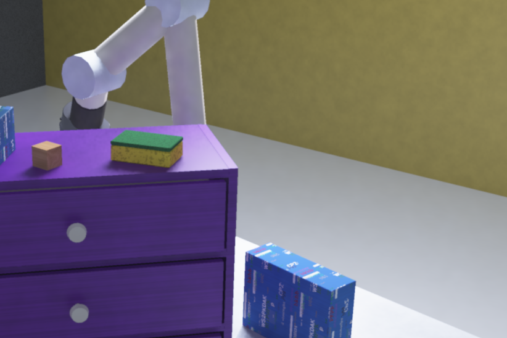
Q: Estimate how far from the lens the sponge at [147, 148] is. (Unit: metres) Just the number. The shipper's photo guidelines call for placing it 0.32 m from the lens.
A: 1.45
